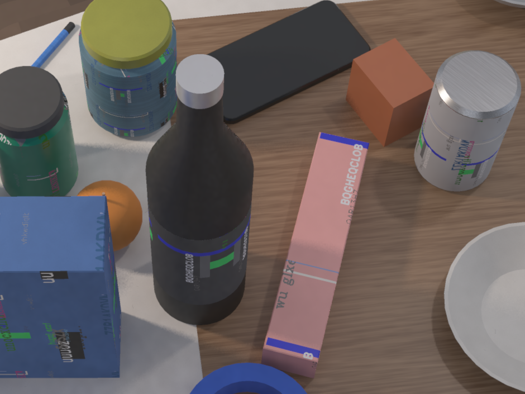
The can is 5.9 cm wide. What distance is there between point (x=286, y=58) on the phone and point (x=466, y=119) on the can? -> 19.7 cm
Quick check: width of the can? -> 5.9 cm
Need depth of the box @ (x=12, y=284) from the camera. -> The depth is 76.3 cm.
